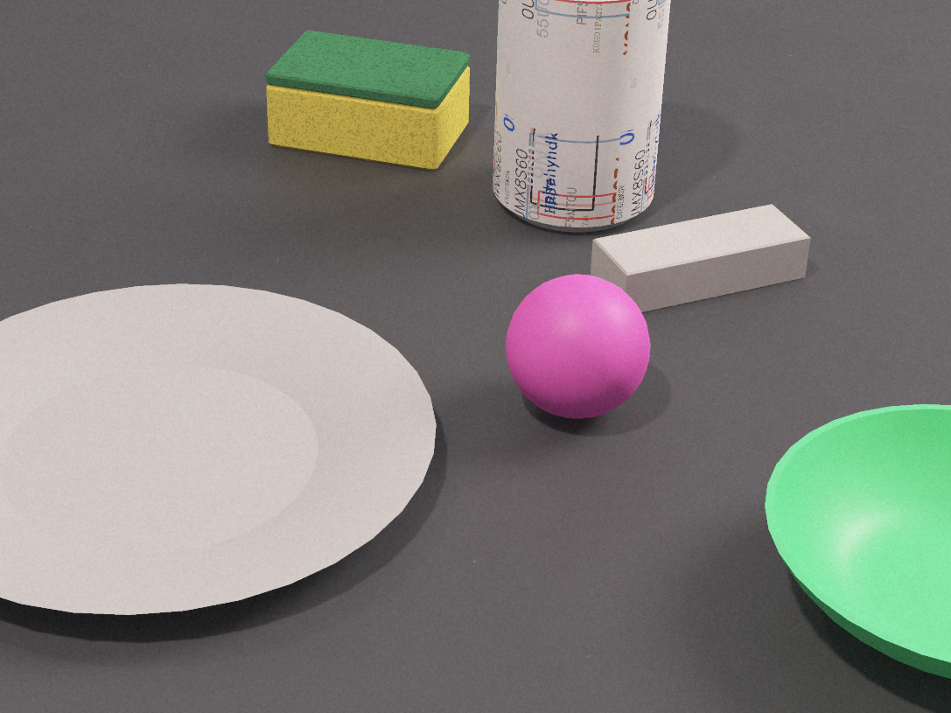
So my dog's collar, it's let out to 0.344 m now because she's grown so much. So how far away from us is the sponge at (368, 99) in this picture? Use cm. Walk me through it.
True size ≈ 10.3 cm
Edges: (267, 85), (468, 114)
Size in pixels = √((468 − 267)² + (114 − 85)²) = 203 px
Focal length ≈ 1810 px
Depth = focal length × true size / size in pixels = 1810 × 10.3 / 203 = 91.8 cm
